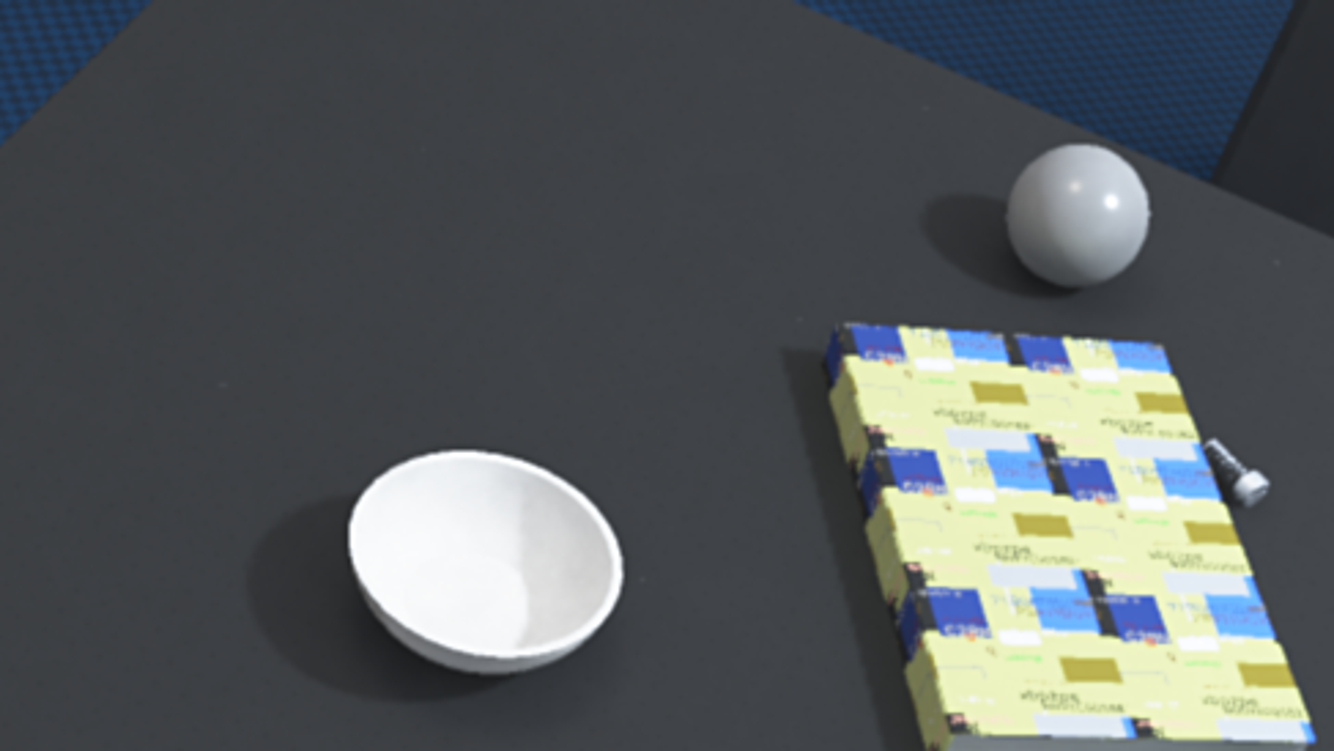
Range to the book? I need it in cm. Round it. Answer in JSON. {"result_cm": 112}
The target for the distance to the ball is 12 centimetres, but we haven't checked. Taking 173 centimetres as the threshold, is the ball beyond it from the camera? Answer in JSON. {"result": false}
